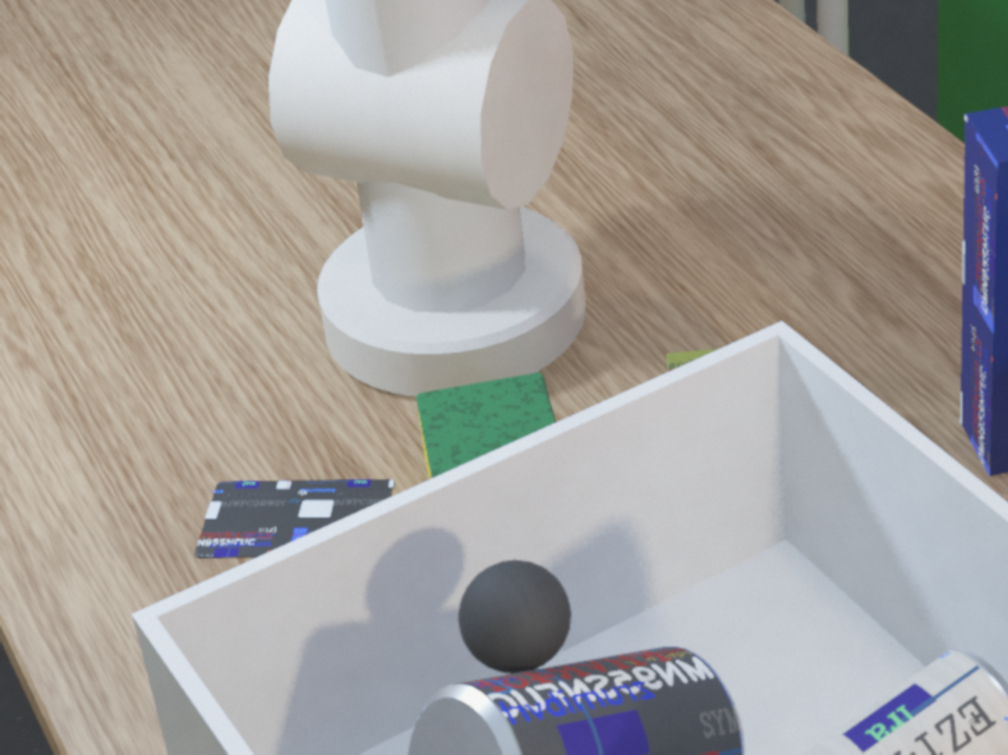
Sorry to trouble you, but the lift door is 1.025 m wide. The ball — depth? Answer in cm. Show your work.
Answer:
Real size ≈ 4.2 cm
Opposite edges: (459, 627), (569, 605)
Apparent size = √((569 - 459)² + (627 - 605)²) = 112 px
Focal length ≈ 2320 px
Distance from the camera = focal length × real size / apparent size = 2320 × 4.2 / 112 = 87.0 cm
